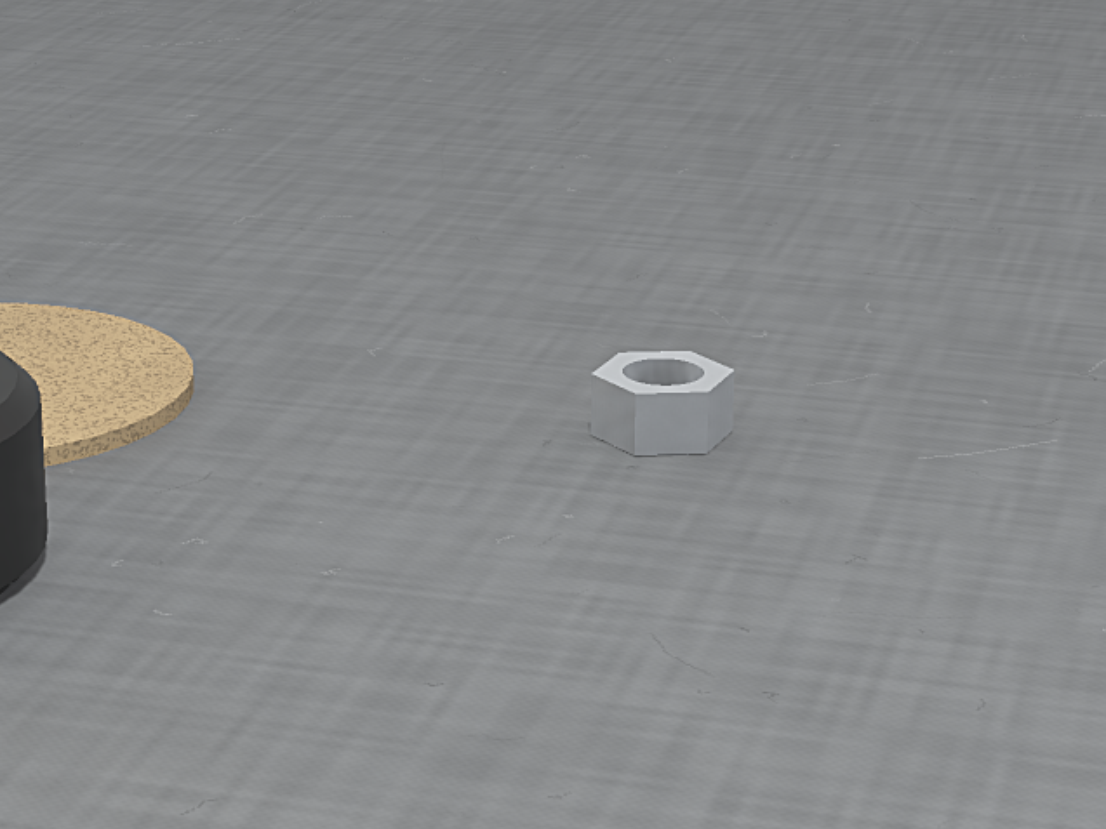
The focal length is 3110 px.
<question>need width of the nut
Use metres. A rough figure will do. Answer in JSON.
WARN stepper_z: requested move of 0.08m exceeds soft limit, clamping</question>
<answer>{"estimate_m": 0.03}</answer>
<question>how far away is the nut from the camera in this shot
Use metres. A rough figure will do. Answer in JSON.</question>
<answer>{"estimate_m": 0.63}</answer>
